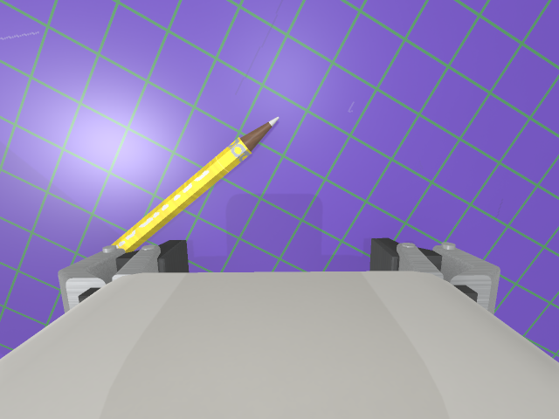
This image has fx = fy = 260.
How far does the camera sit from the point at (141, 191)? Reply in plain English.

The point at (141, 191) sits about 126 mm away.

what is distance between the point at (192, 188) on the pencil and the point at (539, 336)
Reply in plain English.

Estimated: 196 mm.

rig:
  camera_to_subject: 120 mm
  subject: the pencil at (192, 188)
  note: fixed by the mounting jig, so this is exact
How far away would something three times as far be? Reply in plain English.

That comes to 360 mm.

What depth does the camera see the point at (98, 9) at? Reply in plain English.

113 mm.

